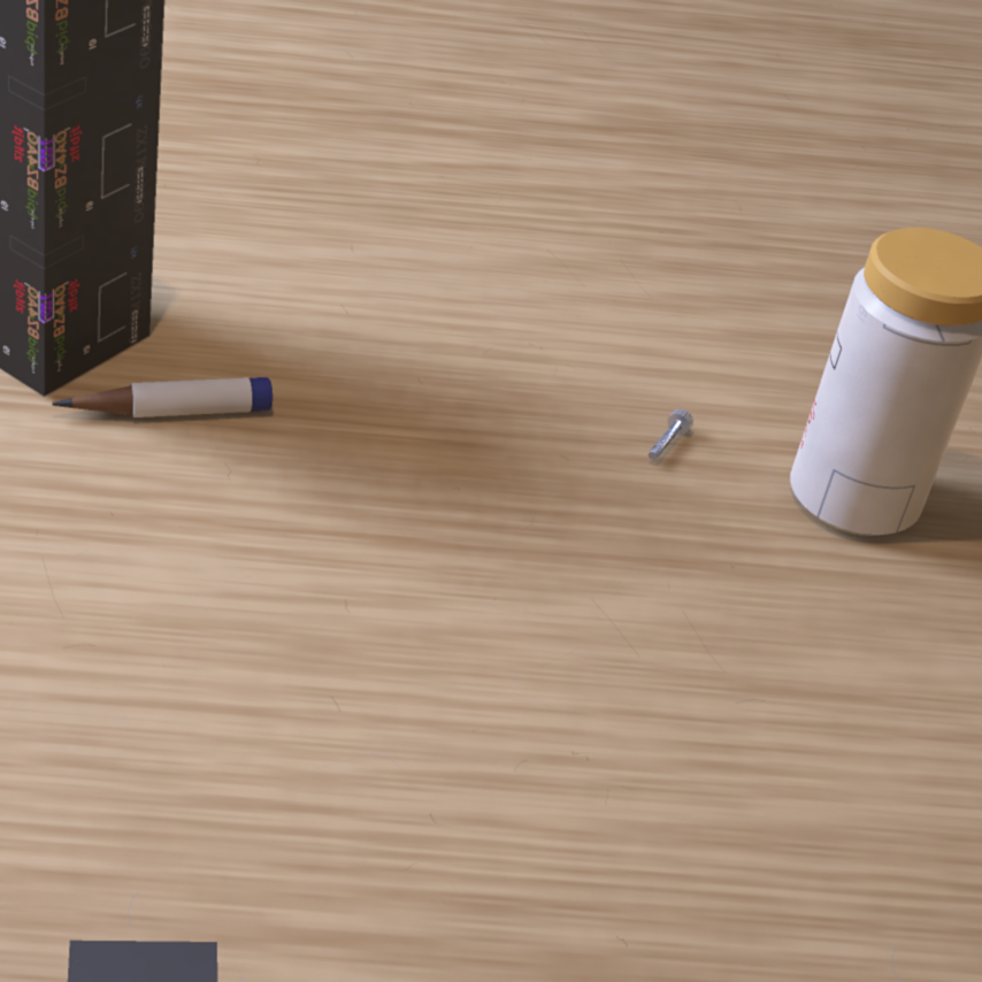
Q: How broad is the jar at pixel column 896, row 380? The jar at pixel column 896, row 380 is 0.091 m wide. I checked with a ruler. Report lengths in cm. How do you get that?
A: True size = 9.1 cm (from the question)
No estimate is needed, so the answer is 9.1 cm.
